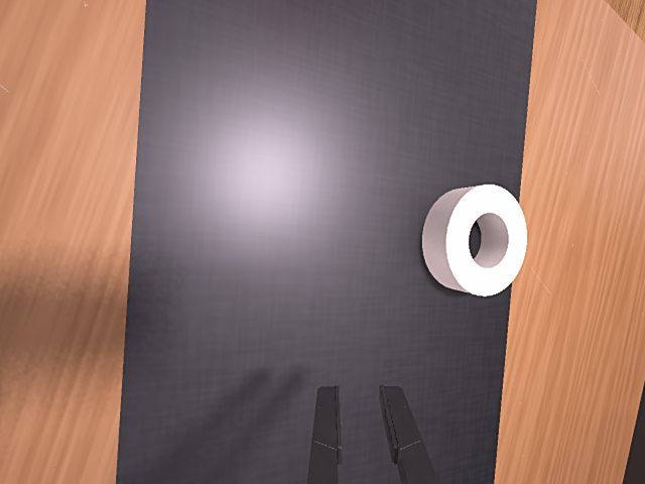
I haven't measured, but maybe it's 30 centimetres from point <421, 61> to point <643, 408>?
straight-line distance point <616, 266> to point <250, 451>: 31.2 centimetres.
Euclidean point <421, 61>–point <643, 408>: 61.1 centimetres.
